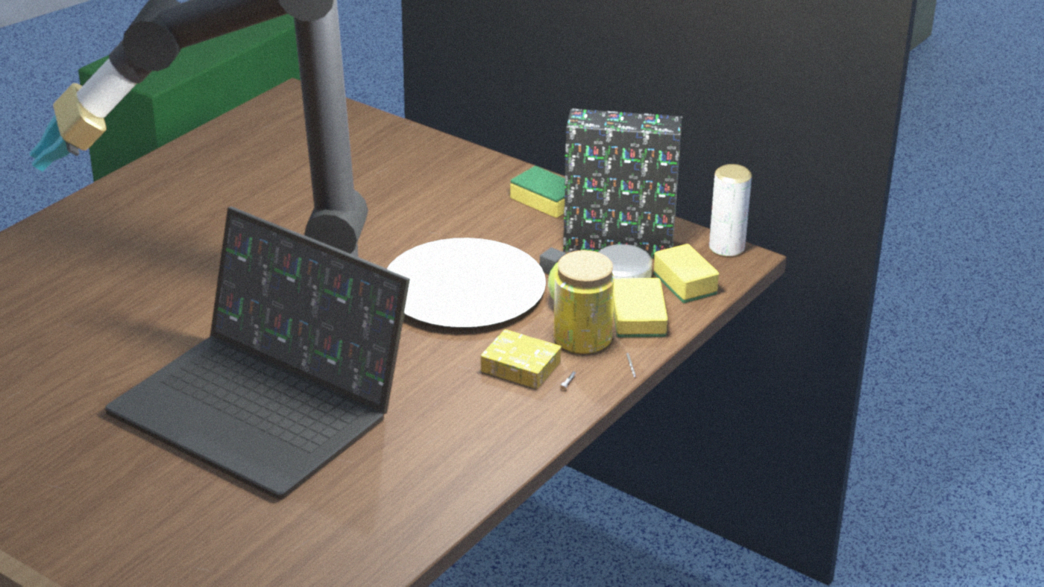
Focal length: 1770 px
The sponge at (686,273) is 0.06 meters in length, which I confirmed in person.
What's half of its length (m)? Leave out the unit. 0.03
